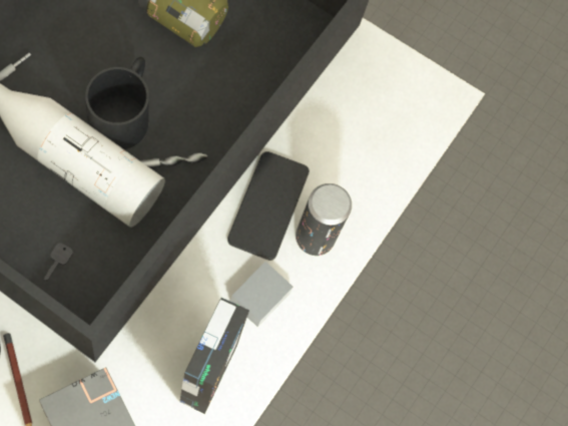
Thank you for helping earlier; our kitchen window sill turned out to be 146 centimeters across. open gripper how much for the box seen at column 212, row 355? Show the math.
Depth ≈ 132.7 cm
Edges: (196, 347), (229, 363)
Apparent size = √((229 − 196)² + (363 − 347)²) = 37 px
Focal length ≈ 1190 px
True size = depth × apparent size ÷ focal length = 132.7 × 37 ÷ 1190 = 4.1 cm
